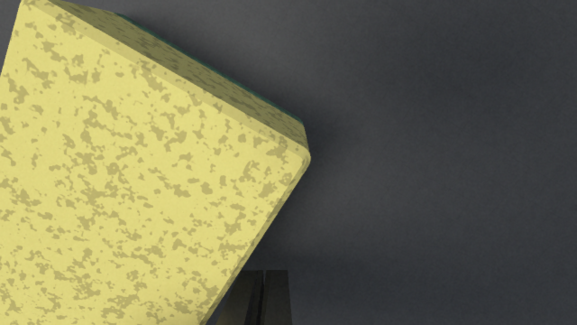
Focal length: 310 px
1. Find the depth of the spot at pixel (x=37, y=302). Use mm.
87 mm.
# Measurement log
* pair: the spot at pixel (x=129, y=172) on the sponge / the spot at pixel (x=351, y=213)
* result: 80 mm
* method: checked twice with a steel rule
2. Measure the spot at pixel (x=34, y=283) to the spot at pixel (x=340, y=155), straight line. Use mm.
100 mm.
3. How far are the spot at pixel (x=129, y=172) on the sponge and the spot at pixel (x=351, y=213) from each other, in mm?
80 mm.
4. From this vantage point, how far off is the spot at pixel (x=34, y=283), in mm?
85 mm.
